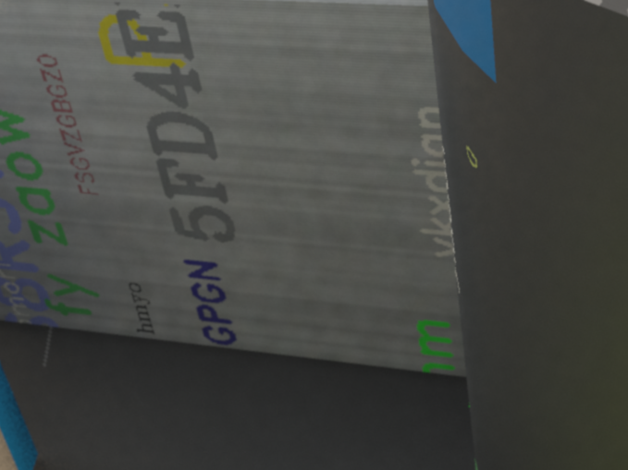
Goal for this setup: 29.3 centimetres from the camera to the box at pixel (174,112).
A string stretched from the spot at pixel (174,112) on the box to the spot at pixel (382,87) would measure 3.5 centimetres.
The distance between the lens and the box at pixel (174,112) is 22.1 centimetres.
